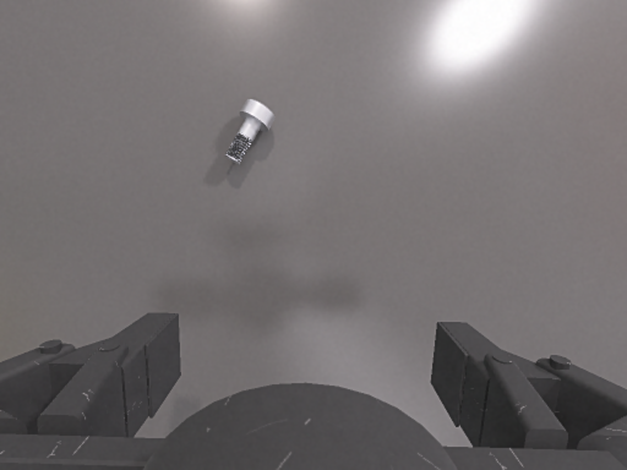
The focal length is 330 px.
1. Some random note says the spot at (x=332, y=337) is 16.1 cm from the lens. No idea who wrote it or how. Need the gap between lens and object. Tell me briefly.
It's roughly 16.7 cm from the lens.
